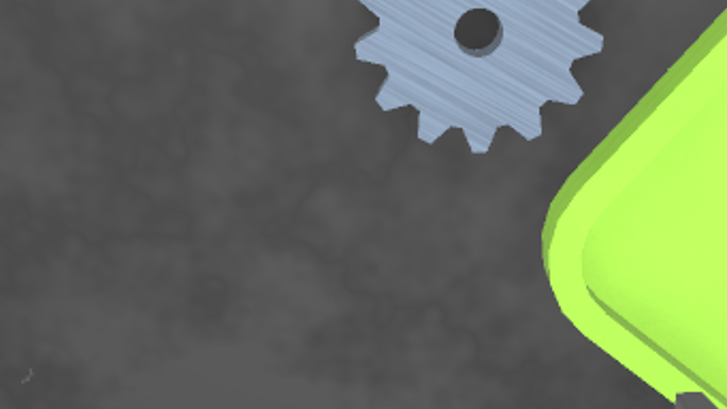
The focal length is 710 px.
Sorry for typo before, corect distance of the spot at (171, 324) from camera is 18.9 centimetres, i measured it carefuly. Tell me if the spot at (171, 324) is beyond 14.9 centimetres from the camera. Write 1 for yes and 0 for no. 1
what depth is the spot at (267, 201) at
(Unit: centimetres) 17.4
